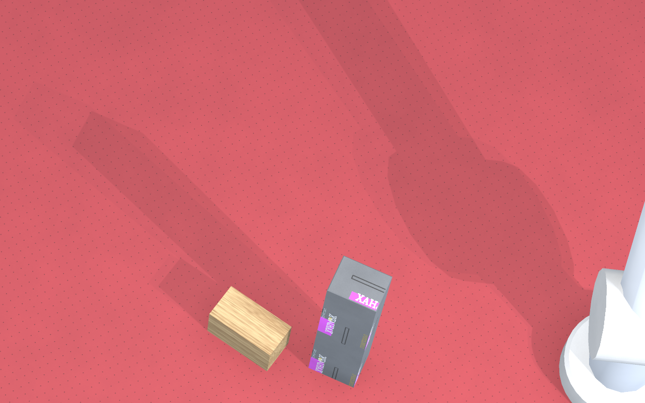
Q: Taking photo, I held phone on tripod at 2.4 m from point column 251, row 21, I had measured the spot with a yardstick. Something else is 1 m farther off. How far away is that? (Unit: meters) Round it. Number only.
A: 3.4
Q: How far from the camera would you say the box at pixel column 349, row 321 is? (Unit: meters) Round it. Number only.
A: 2.1
